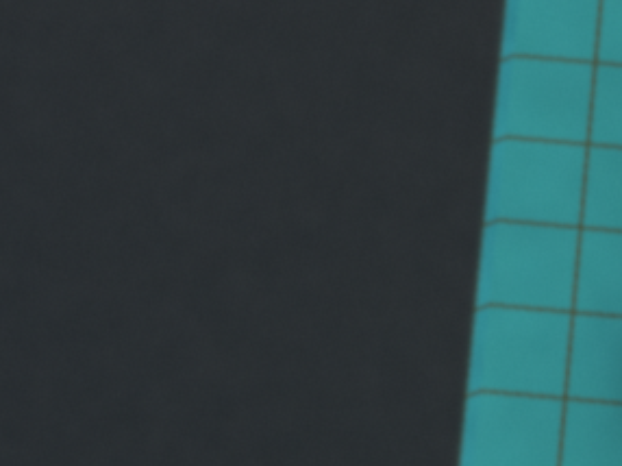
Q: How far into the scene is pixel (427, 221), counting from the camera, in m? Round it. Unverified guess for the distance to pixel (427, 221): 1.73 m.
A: Maybe 1.68 m.
